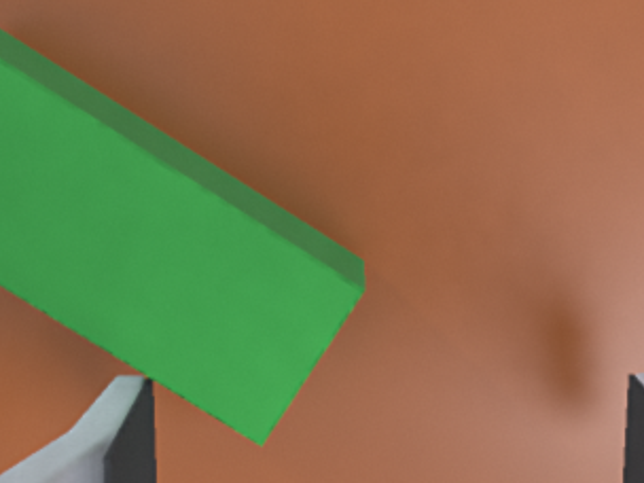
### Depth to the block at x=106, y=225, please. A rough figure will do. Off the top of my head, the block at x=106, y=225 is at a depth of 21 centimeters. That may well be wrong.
Approximately 16 centimeters.

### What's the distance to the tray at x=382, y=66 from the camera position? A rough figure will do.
About 18 centimeters from the camera.

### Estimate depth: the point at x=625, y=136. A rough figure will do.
Depth: 18 centimeters.

